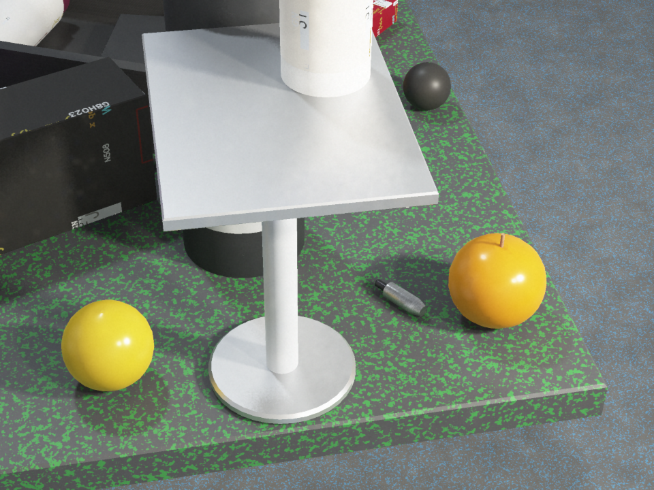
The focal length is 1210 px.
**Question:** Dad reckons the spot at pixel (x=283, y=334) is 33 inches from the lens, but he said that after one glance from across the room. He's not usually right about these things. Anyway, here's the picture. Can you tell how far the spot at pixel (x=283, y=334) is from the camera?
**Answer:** Its depth is about 29.3 inches.

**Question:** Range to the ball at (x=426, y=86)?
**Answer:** Close to 39 inches.

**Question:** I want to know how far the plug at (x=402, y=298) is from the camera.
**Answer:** About 32.3 inches.

